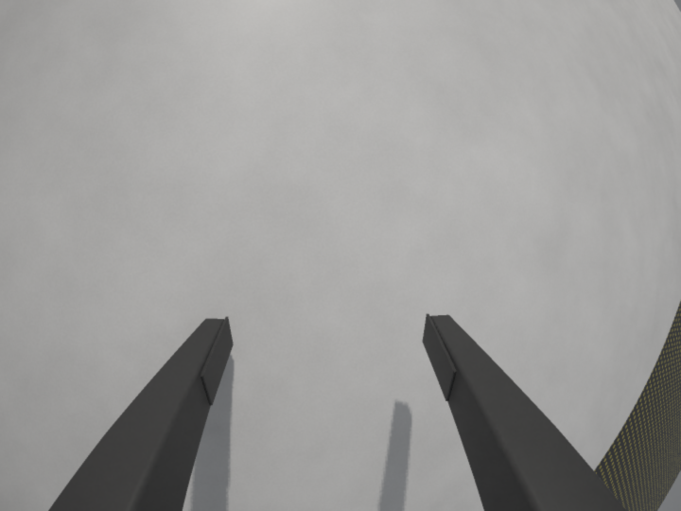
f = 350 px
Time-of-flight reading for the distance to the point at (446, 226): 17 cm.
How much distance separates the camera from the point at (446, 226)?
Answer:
17 cm
